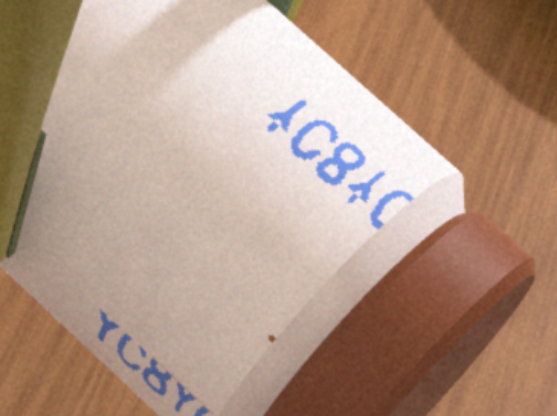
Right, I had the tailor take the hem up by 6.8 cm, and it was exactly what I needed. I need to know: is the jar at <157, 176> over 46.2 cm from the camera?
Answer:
nope
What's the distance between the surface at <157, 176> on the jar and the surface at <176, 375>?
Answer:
3.1 cm
